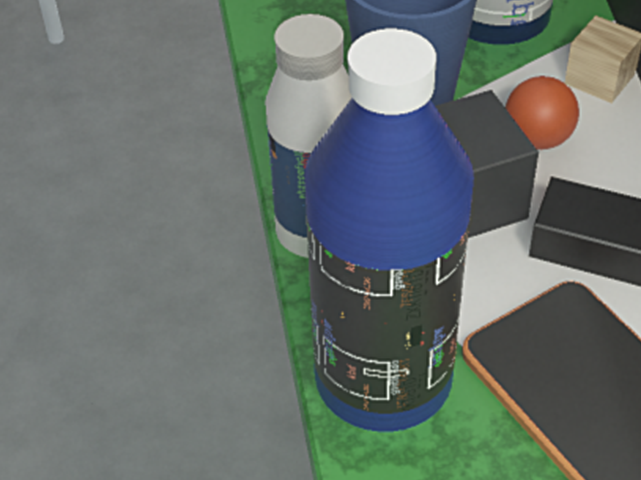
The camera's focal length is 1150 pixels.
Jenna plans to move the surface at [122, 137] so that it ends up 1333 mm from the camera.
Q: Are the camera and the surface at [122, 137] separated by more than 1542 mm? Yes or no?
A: yes
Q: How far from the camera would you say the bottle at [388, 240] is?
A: 416 mm
